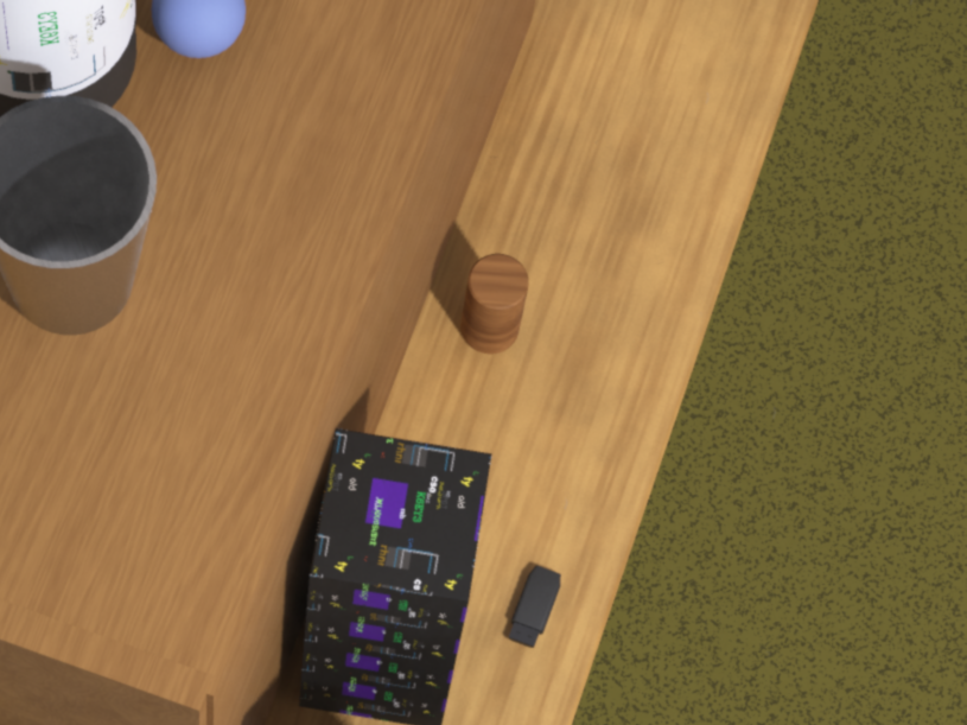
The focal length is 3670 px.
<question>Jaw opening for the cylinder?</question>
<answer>0.03 meters</answer>
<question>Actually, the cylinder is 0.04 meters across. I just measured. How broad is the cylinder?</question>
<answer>0.04 meters</answer>
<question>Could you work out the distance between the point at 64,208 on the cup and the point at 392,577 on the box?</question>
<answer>0.3 meters</answer>
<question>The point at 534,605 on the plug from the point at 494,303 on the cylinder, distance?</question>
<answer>0.21 meters</answer>
